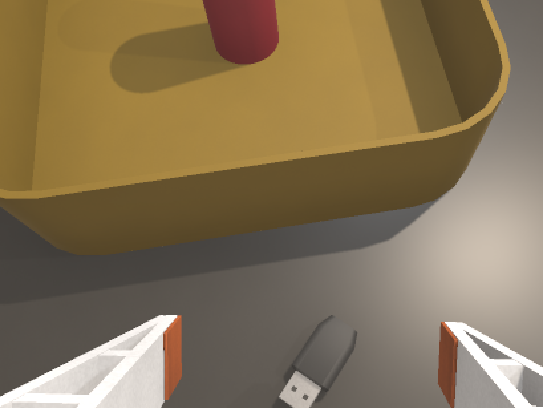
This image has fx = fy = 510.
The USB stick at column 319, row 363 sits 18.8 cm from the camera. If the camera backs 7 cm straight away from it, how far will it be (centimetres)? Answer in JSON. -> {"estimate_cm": 25.8}
